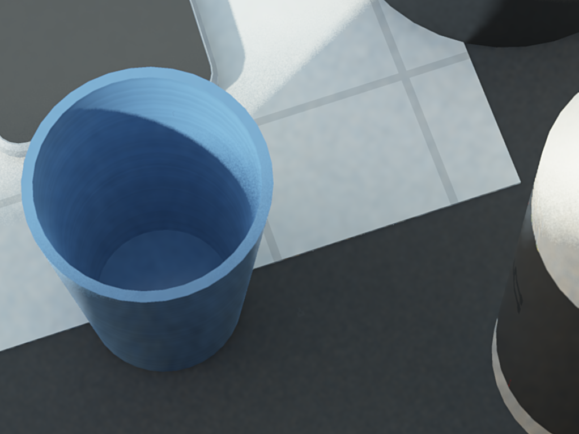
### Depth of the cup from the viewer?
That's 68 centimeters.

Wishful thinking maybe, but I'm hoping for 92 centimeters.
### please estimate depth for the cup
68 centimeters from the camera.

